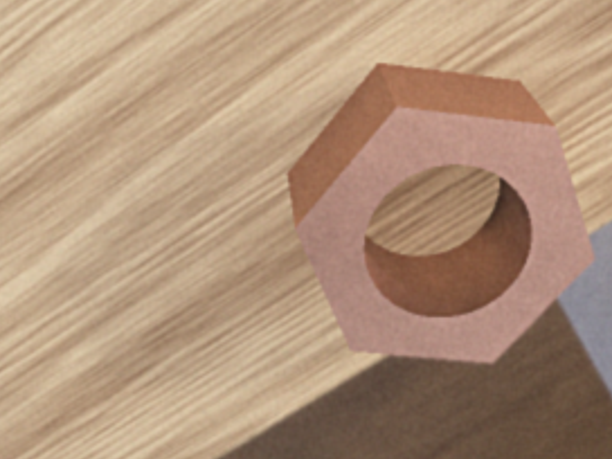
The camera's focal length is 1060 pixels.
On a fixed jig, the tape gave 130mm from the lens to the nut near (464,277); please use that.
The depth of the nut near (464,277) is 130mm.
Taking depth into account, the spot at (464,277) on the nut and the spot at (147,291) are 41mm apart.
